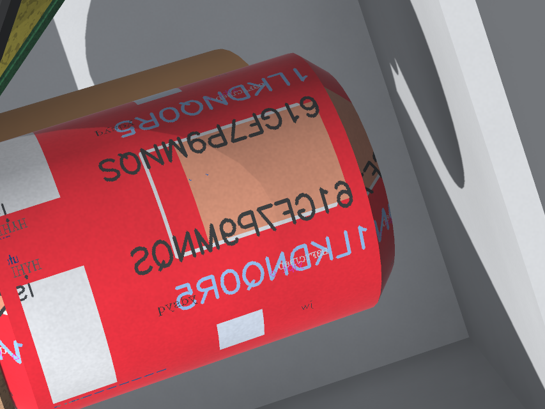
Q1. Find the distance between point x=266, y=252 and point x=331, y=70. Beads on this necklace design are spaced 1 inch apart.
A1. 8.1 inches

